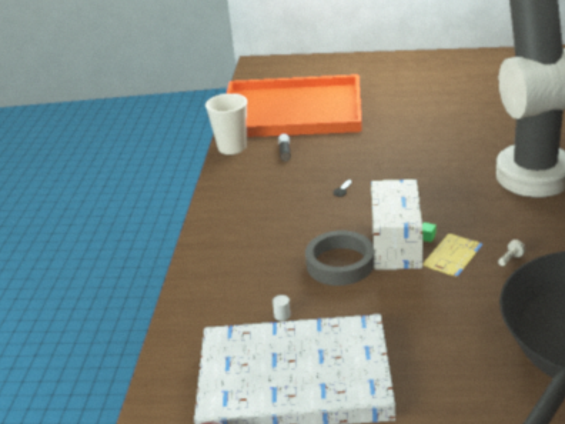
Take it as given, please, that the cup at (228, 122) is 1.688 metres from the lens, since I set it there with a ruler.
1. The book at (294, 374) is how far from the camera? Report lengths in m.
1.154
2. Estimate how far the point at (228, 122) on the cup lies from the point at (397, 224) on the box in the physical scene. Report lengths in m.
0.504
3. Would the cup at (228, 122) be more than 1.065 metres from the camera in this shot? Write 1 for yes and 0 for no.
1
